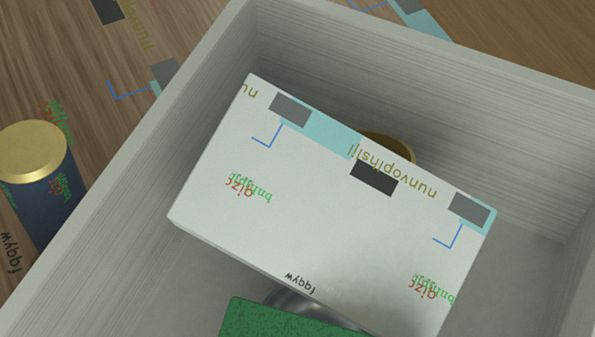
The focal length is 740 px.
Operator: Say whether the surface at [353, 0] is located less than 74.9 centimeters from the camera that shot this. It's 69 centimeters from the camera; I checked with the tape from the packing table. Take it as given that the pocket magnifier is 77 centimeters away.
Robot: yes
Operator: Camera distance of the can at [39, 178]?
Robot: roughly 43.5 centimeters
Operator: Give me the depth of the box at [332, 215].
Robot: roughly 37.2 centimeters
